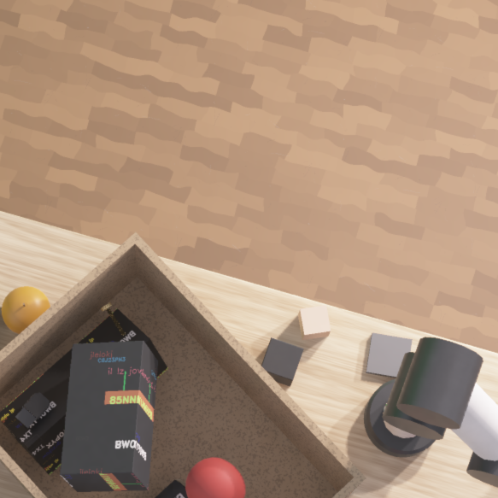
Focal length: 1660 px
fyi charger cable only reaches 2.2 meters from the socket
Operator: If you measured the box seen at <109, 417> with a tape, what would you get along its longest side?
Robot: 0.18 meters.
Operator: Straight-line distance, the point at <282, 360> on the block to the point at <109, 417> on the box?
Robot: 0.27 meters.
